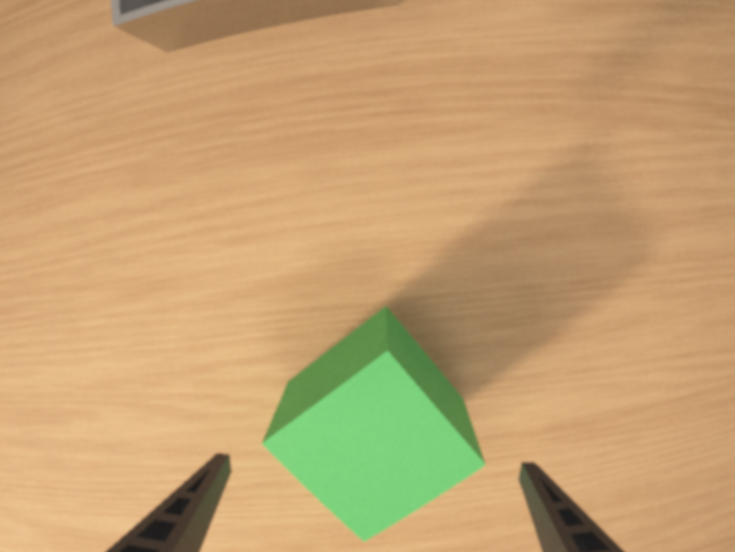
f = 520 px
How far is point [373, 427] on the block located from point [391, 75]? 125 millimeters
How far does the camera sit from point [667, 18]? 175 millimeters
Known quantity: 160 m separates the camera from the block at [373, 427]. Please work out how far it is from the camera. About 157 millimeters, going by the photo. Is 160 m a typo?
